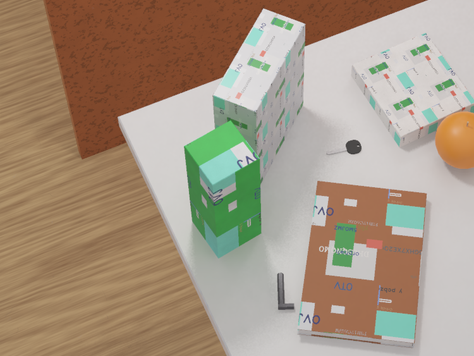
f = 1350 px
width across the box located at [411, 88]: 0.13 m
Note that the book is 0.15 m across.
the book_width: 0.15 m
